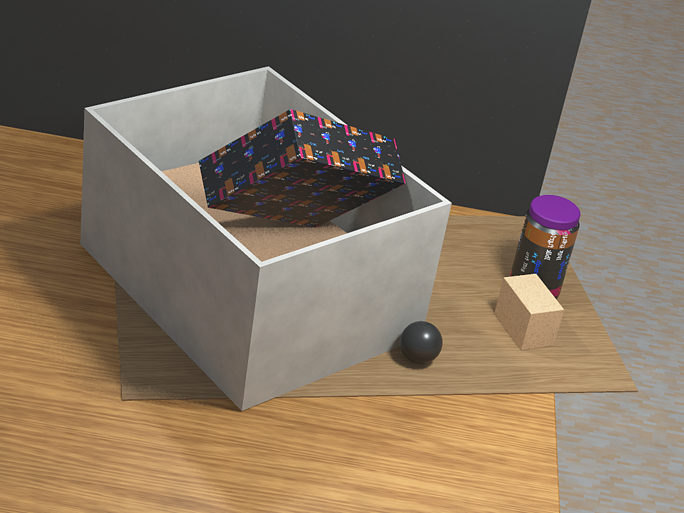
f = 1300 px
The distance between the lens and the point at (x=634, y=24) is 4.53 m.
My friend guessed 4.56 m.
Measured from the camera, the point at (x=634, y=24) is 4.53 m away.
